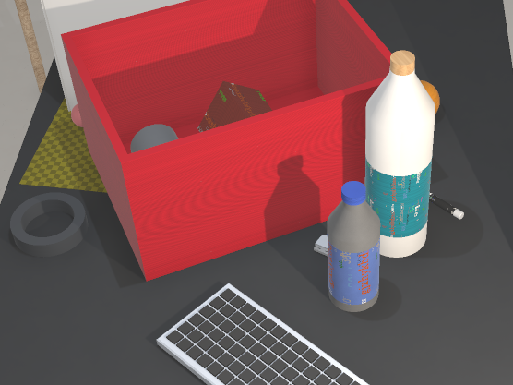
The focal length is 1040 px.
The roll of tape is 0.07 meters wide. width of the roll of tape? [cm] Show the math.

True span = 7.0 cm (given)
So the width is 7.0 cm.
